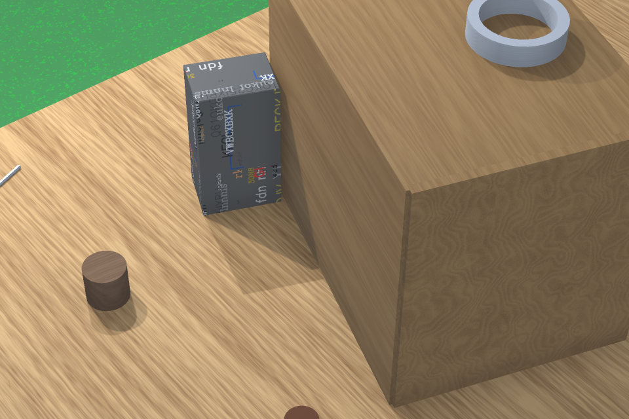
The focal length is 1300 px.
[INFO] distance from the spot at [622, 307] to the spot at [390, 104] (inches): 14
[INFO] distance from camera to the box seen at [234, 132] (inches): 56
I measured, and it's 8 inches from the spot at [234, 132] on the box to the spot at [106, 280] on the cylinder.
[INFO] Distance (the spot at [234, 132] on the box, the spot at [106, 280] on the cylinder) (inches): 8
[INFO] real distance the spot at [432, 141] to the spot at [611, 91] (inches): 7
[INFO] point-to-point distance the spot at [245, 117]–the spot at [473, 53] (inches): 11
